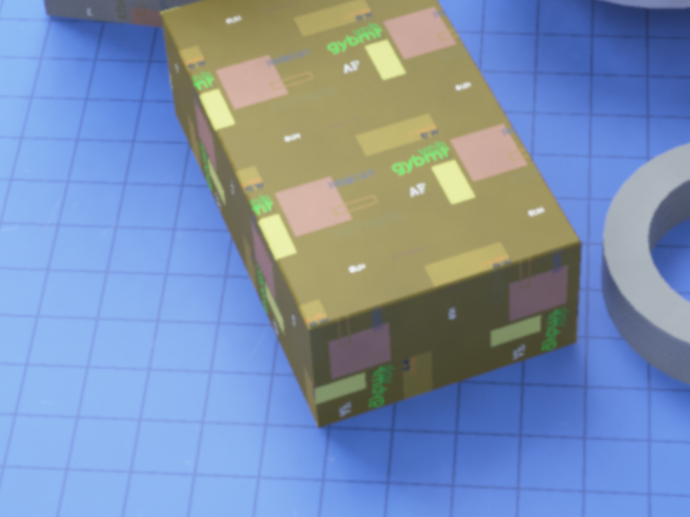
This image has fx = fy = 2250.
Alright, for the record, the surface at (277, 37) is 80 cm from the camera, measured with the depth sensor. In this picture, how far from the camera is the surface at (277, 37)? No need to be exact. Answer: 80 cm
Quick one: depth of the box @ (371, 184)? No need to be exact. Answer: 75 cm
